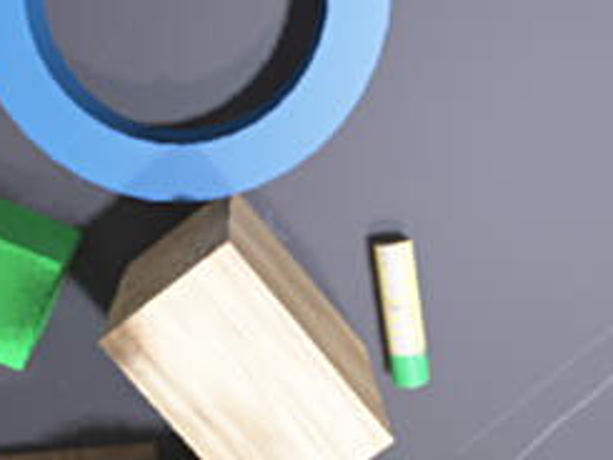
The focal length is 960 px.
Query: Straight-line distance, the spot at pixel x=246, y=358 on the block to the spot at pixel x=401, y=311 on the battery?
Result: 7 cm
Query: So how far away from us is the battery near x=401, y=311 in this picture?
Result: 28 cm
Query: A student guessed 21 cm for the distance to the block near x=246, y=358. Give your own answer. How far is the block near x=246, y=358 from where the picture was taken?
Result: 23 cm
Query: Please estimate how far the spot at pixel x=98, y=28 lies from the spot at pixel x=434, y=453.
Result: 16 cm
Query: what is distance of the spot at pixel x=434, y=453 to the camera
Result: 30 cm
